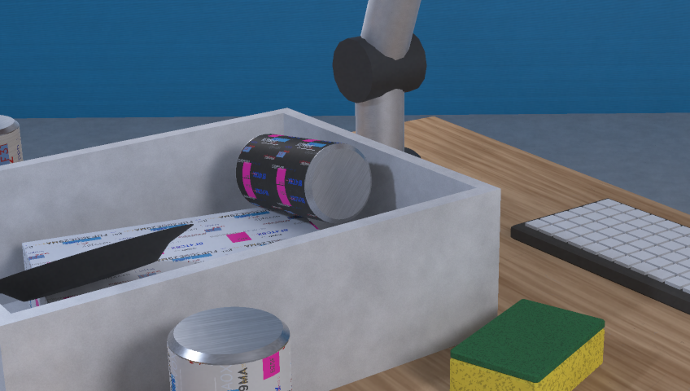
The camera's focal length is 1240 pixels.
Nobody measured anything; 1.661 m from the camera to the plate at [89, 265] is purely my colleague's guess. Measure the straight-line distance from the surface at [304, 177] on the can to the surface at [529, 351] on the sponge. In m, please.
0.238 m.

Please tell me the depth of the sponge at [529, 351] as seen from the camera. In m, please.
0.873 m.

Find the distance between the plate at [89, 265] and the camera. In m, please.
0.833 m.

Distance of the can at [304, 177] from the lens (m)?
0.993 m.

